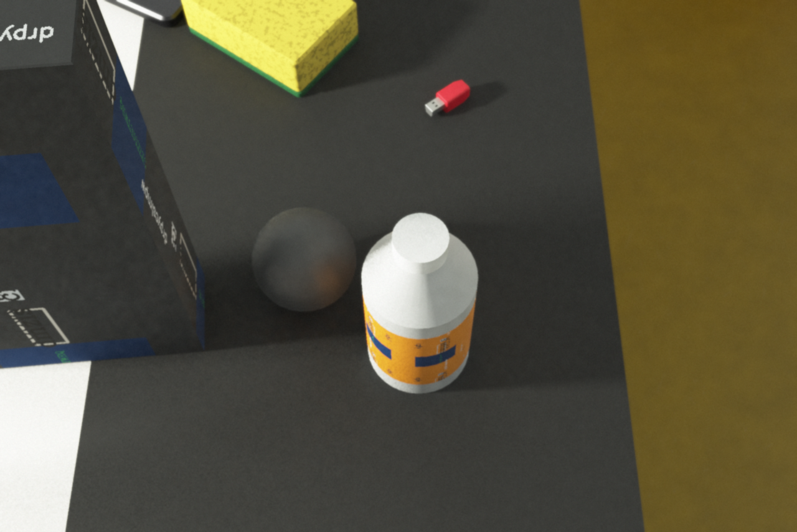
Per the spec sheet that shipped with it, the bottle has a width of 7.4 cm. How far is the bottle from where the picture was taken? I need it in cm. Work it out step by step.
Physical size = 7.4 cm (from the question)
Edges: (363, 297), (473, 309)
Apparent size = sqrt((473 - 363)^2 + (309 - 297)^2) = 111 px
Focal length: about 990 px
Distance = focal length * physical size / apparent size = 990 * 7.4 / 111 = 66.0 cm
